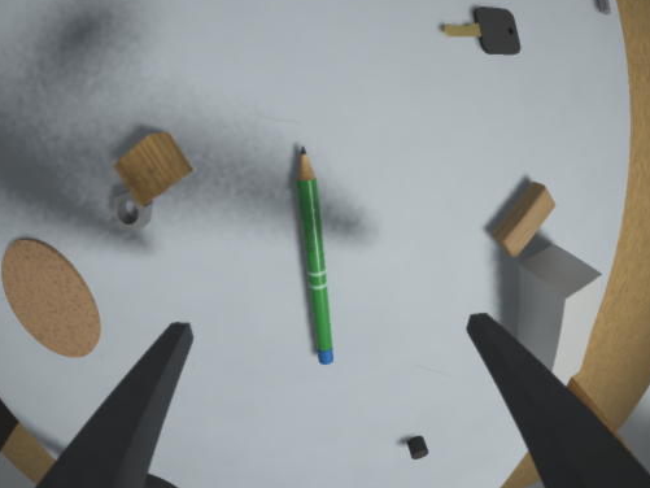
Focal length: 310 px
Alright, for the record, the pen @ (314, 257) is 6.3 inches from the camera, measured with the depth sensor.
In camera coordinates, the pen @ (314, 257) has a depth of 6.3 inches.
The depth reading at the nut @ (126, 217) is 5.7 inches.
